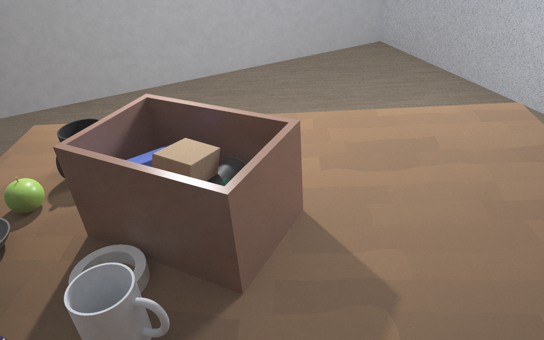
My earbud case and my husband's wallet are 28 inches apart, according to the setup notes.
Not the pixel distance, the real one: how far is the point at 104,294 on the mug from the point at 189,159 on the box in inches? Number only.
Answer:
8
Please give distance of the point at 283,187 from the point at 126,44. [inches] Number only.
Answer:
129
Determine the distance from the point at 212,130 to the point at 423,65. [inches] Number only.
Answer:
137
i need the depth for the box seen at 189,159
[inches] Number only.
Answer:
23
